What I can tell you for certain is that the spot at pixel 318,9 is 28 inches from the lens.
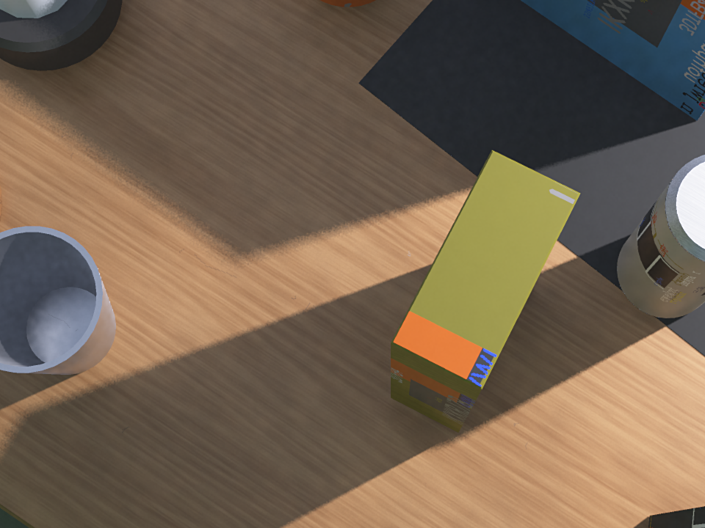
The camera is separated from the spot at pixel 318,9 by 28 inches.
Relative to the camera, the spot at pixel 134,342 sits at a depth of 26.4 inches.
